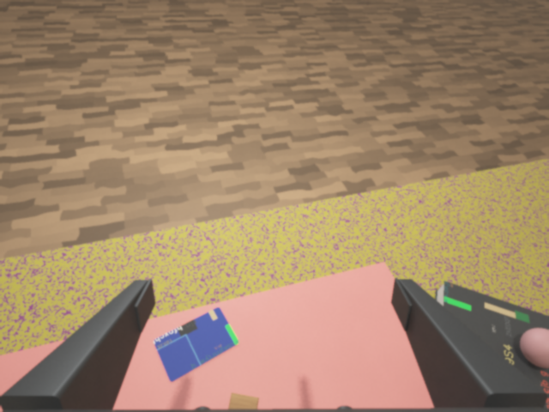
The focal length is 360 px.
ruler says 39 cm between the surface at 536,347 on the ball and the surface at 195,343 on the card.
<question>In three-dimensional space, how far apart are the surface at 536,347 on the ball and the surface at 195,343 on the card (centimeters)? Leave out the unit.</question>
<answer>39</answer>
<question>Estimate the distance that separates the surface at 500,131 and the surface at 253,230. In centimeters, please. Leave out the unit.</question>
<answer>201.1</answer>
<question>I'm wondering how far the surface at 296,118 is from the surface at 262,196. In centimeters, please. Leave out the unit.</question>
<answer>60.6</answer>
